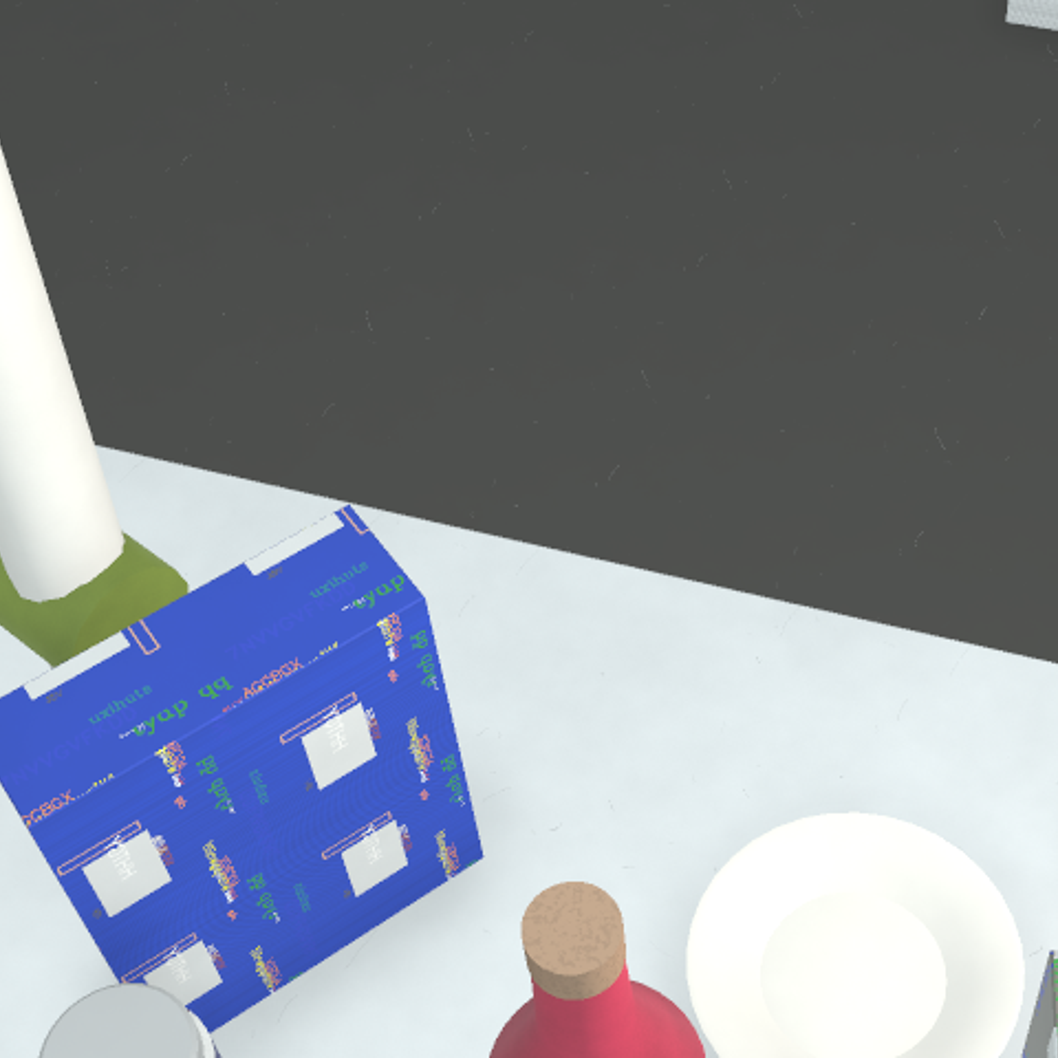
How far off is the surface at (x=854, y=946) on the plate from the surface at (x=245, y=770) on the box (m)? 0.294 m
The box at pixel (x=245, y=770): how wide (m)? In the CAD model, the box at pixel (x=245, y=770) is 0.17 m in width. 0.17 m
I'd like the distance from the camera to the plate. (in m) 0.914 m
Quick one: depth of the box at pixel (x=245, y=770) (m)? 0.783 m
